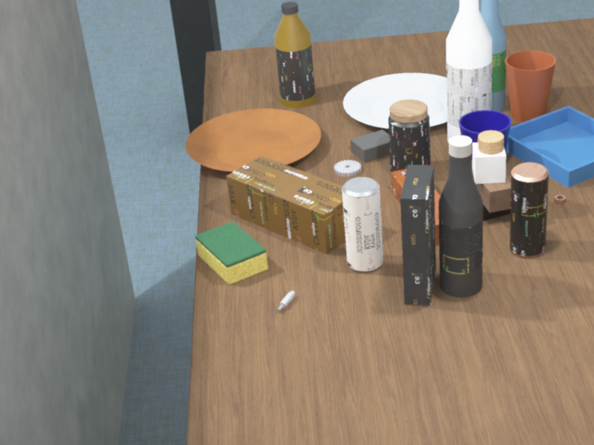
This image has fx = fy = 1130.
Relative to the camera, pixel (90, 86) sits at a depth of 2.4 m.
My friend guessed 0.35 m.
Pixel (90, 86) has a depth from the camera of 2.4 m.
